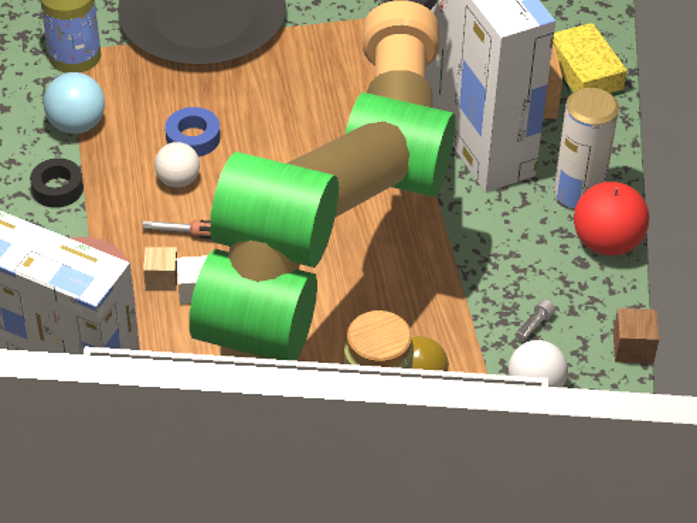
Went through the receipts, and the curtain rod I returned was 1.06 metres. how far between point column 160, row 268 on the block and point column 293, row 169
0.29 metres
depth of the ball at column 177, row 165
1.88 metres
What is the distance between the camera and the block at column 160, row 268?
1.8 metres
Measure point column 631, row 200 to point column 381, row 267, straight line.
0.26 metres
